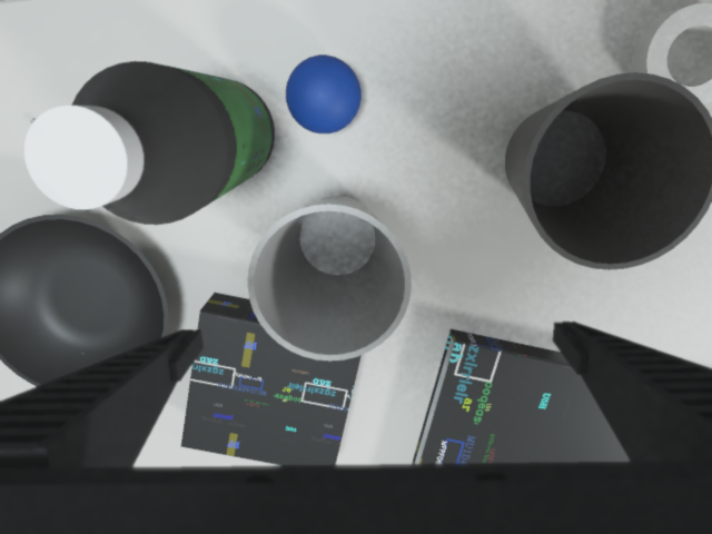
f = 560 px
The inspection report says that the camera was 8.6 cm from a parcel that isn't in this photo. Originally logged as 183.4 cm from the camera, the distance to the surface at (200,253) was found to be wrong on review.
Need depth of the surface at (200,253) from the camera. 36.1 cm
